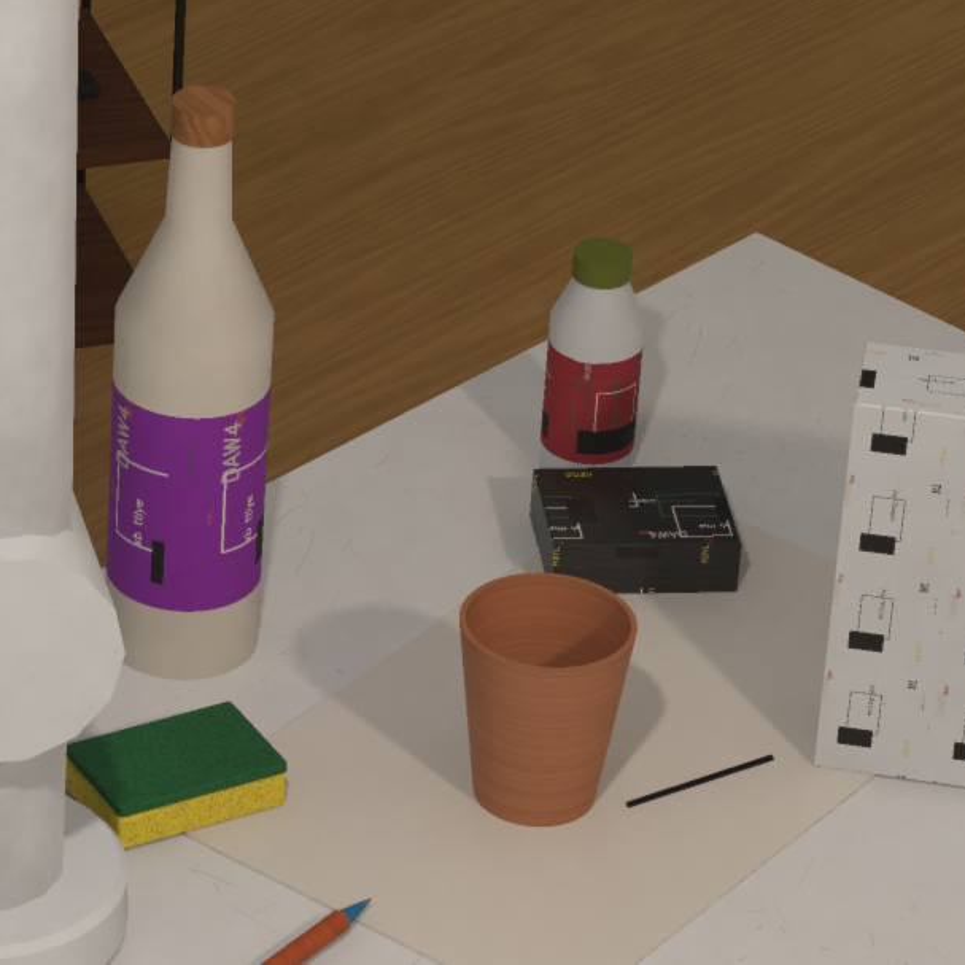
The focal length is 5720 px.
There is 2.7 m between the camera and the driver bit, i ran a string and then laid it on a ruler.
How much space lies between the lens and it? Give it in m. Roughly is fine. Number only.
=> 2.7
